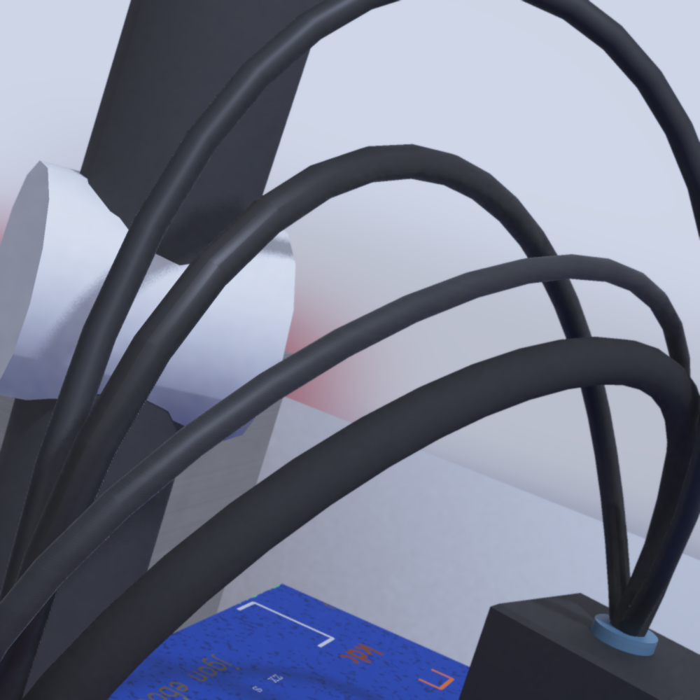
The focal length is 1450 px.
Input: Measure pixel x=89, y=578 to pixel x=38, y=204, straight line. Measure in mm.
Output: 118 mm.
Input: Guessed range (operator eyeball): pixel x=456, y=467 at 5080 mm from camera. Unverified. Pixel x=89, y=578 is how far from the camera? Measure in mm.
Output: 455 mm.
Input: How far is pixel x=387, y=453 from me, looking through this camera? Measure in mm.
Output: 336 mm.
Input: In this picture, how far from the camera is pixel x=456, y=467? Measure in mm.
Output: 4789 mm.
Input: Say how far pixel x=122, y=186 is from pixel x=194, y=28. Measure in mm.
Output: 51 mm.
